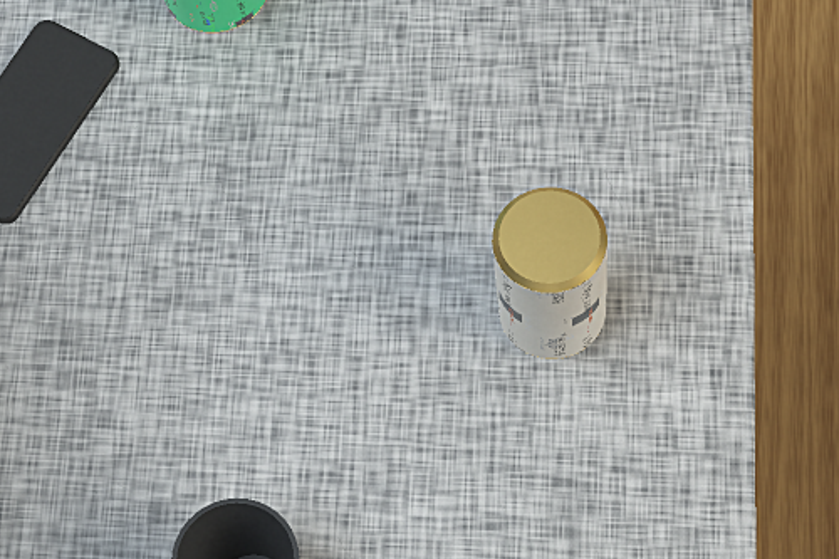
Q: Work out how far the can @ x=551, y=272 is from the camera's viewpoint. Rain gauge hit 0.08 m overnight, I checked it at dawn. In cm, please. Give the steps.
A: Real size ≈ 6.4 cm
Edge pixels: (495, 273), (606, 273)
Apparent size = 606 − 495 = 111 px
Focal length ≈ 2260 px
Depth = focal length × real size ÷ apparent size = 2260 × 6.4 ÷ 111 = 130.3 cm
